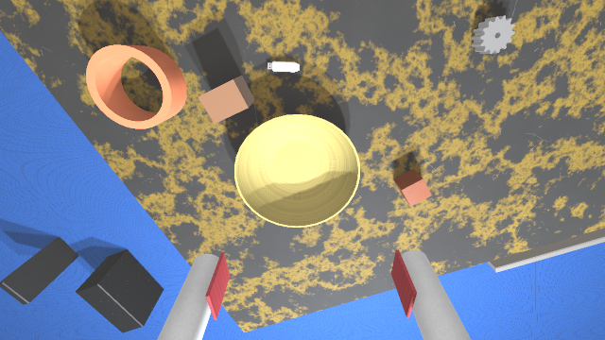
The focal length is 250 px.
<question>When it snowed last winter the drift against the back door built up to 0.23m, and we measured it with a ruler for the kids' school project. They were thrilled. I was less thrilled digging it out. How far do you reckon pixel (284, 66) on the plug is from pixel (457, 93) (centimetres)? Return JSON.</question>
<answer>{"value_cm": 24.7}</answer>
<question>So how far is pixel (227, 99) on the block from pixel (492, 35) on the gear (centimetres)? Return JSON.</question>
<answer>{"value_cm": 33.5}</answer>
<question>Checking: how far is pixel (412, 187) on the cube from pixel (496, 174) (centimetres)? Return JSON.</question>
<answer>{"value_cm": 15.9}</answer>
